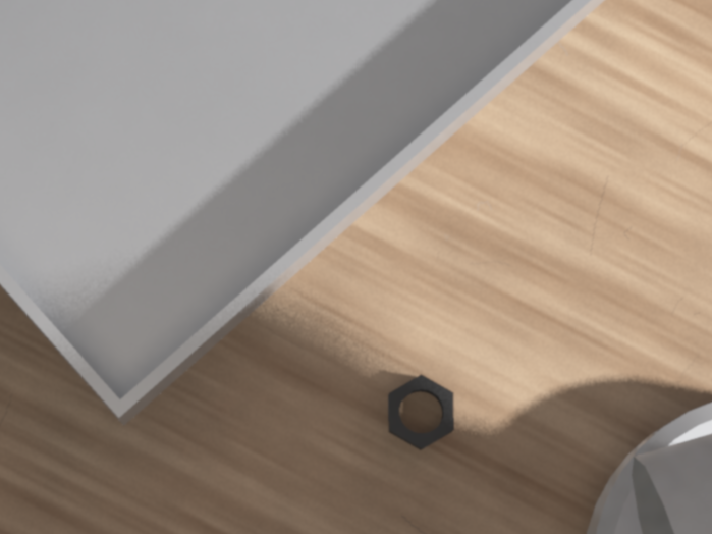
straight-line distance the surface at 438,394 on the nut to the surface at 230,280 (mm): 60
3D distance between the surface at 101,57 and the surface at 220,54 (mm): 30
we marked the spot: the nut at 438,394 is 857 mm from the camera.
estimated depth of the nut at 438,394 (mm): 857
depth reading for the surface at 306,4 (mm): 873
